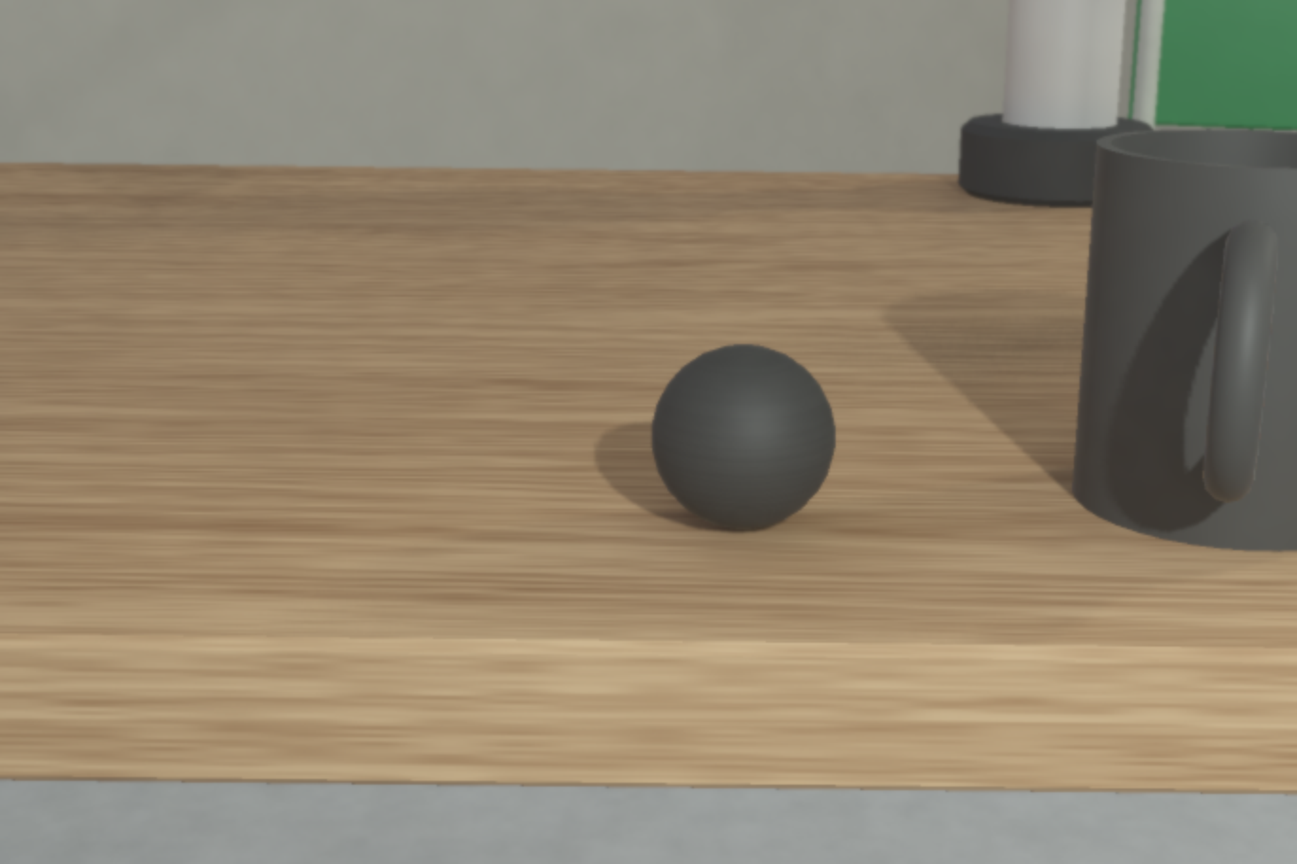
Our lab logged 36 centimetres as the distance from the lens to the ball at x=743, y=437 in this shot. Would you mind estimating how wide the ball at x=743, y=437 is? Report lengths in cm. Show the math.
Distance = 36.0 cm (your figure)
Edge pixels: (653, 436), (834, 436)
Span in pixels = 834 - 653 = 181 px
Focal length ≈ 1720 px
True span = distance * span in pixels / focal length = 36.0 * 181 / 1720 = 3.8 cm
